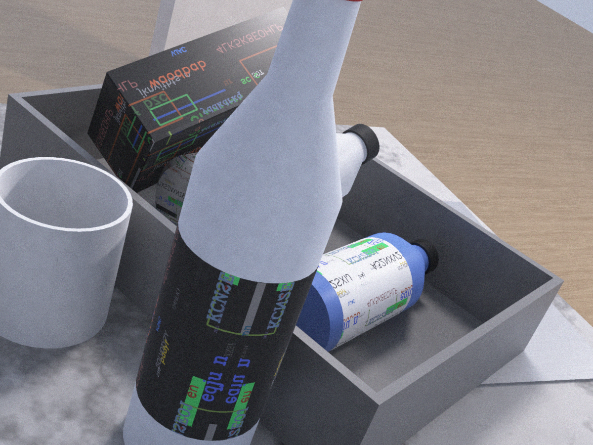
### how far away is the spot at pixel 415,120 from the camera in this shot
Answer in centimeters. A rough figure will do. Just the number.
325

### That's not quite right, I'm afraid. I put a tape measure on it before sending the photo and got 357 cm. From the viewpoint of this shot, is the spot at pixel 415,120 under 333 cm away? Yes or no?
no

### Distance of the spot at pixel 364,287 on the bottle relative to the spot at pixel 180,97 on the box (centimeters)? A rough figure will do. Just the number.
21

